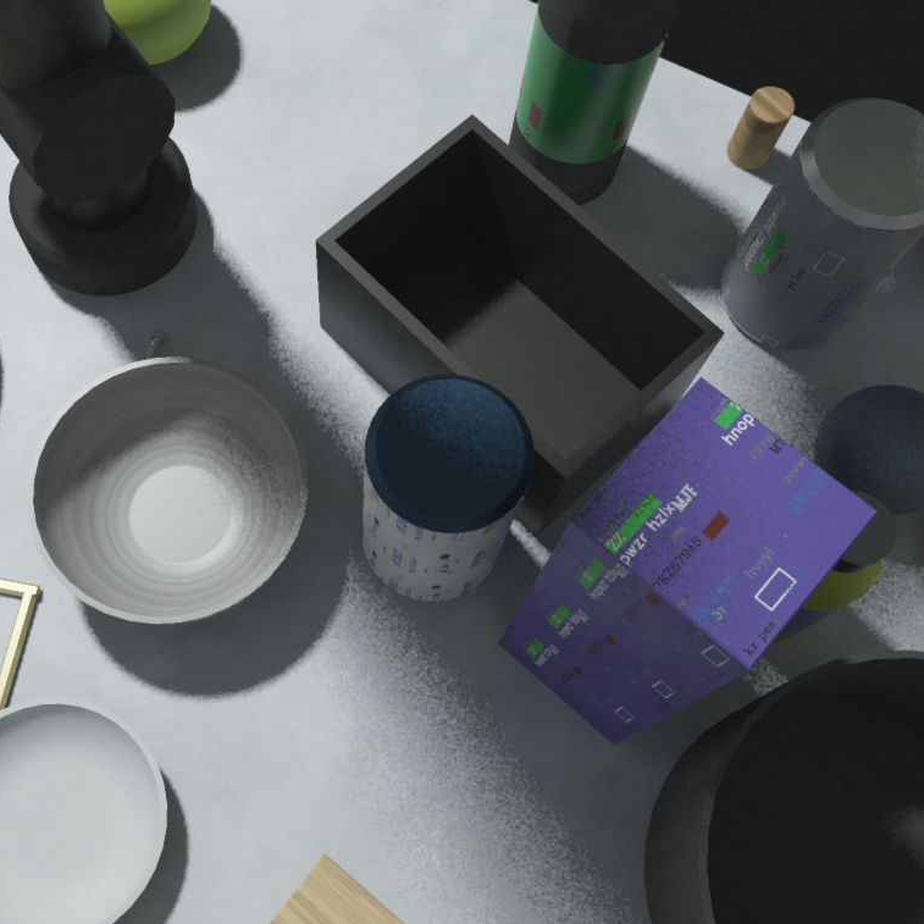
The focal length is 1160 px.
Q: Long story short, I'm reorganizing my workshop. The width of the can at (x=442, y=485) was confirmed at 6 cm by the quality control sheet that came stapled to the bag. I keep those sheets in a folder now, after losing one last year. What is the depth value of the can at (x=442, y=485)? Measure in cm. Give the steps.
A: Real size ≈ 6.0 cm (your figure)
Endpoints: (364, 486), (525, 490)
Size in the image = sqrt((525 - 364)^2 + (490 - 486)^2) = 161 px
Depth = focal length * real size / size in the image = 1160 * 6.0 / 161 = 43.2 cm
